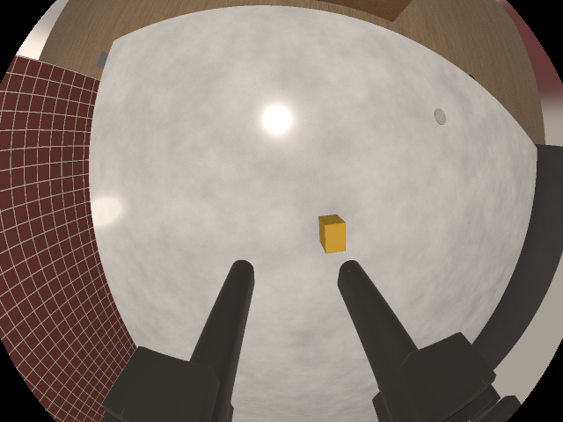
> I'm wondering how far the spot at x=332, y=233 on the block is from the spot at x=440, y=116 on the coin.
~19.9 cm
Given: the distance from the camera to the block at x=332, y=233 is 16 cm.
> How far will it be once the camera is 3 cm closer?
13 cm
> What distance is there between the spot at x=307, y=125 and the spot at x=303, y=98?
~2.8 cm
